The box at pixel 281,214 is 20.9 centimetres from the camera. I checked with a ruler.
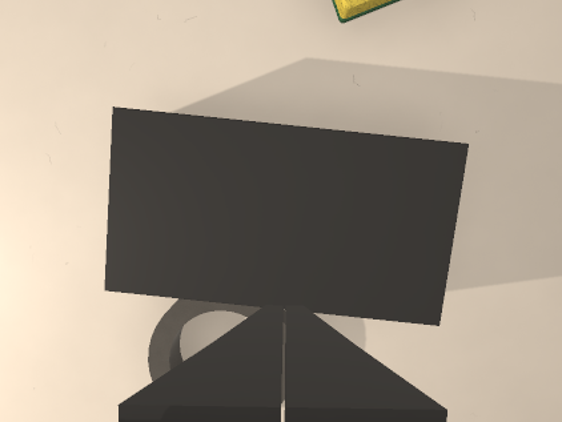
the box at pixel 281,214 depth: 20.9 centimetres.
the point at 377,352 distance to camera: 27.3 centimetres.
